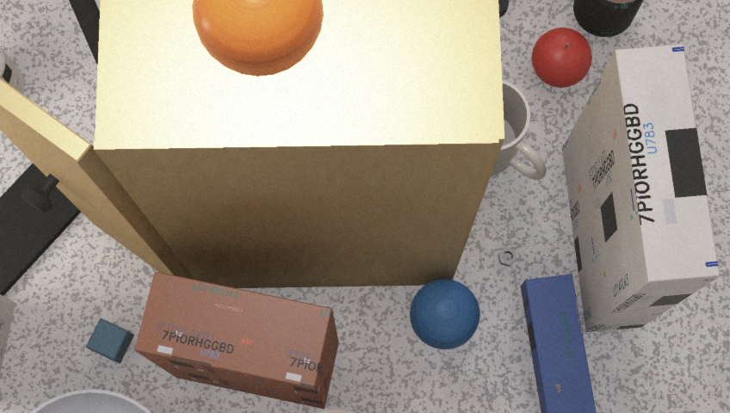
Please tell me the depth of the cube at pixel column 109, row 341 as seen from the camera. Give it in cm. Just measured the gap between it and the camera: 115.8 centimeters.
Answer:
115.8 centimeters.
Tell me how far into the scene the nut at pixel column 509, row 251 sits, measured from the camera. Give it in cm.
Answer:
120.1 centimeters.
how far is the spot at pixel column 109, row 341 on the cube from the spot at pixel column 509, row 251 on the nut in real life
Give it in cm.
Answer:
39.5 centimeters.
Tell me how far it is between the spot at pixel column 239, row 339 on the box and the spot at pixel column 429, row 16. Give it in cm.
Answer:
34.4 centimeters.
